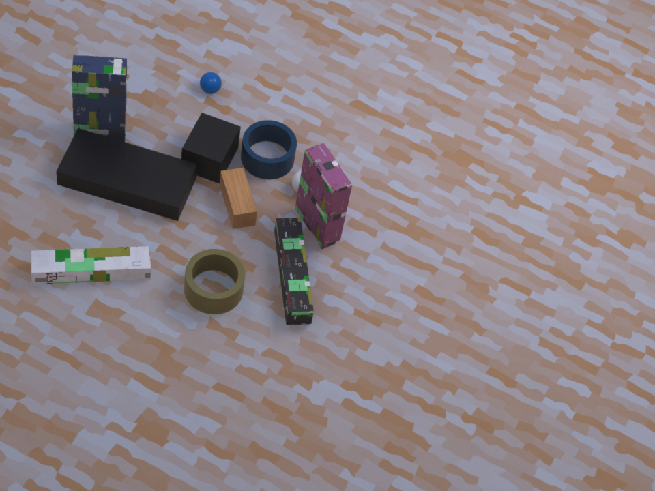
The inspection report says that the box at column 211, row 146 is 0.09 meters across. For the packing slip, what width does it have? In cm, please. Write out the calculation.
Physical size ~ 9.0 cm (as stated)
No estimate is needed, so the answer is 9.0 cm.
